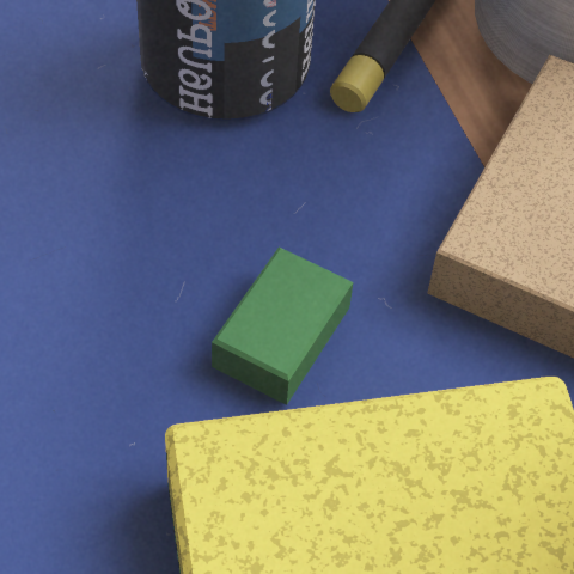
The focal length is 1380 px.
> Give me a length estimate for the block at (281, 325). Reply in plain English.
Somewhere around 1.5 inches.
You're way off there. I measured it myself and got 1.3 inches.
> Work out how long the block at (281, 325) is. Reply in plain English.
No need to estimate: it's 1.3 inches.
